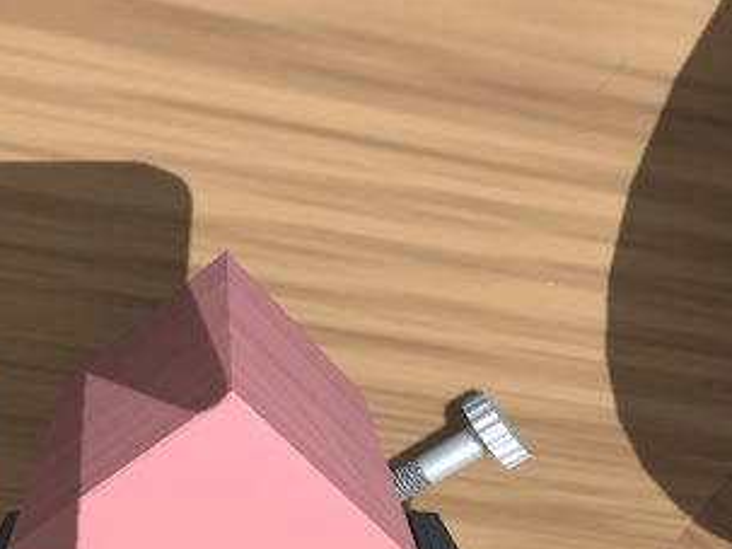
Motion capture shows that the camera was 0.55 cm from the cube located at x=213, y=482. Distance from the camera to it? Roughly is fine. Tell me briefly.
It looks closer to 8 cm, so I'd double-check that 0.55 cm.

